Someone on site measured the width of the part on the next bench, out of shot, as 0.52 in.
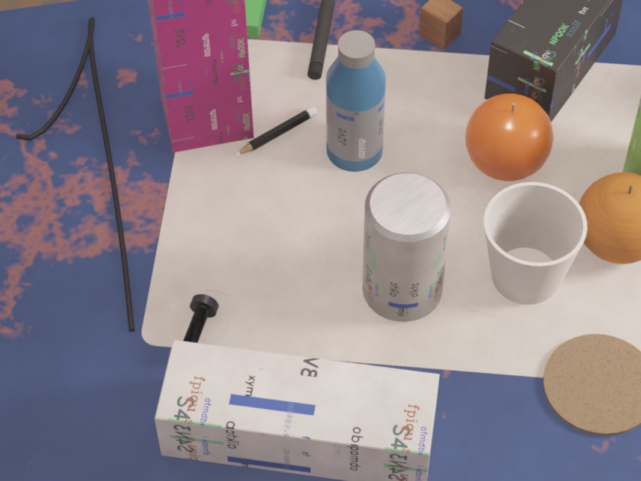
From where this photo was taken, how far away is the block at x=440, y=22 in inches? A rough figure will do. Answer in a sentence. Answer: The camera is 57 in from the block at x=440, y=22.
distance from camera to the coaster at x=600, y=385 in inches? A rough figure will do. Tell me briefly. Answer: About 50 in.
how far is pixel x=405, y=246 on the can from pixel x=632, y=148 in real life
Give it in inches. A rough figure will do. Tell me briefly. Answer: About 10 in apart.
